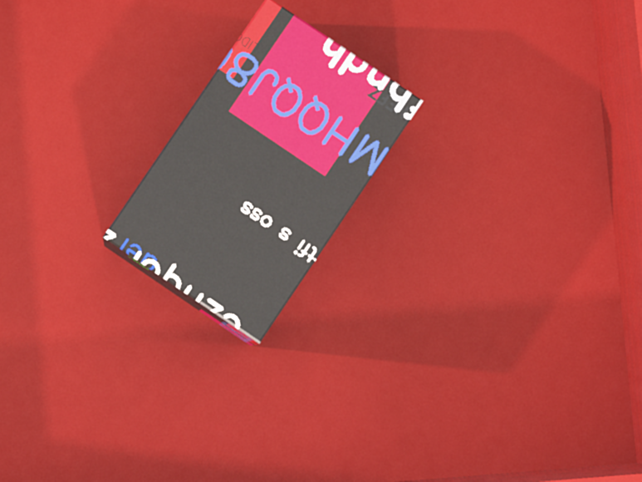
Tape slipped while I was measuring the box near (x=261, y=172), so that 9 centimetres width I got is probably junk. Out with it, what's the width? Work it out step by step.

Distance ≈ 84.2 cm
Edge pixels: (183, 120), (339, 225)
Apparent size = √((339 − 183)² + (225 − 120)²) = 188 px
Focal length ≈ 2090 px
Real size = distance × apparent size / focal length = 84.2 × 188 / 2090 = 7.6 cm
